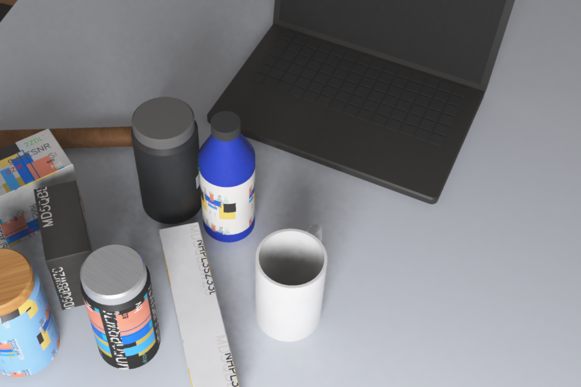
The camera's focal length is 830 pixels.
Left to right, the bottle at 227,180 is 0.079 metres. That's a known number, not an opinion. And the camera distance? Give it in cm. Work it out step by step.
Actual span = 7.9 cm (your figure)
Endpoints: (199, 176), (255, 176)
Span in pixels = 255 - 199 = 56 px
Distance = focal length * actual span / span in pixels = 830 * 7.9 / 56 = 117.1 cm
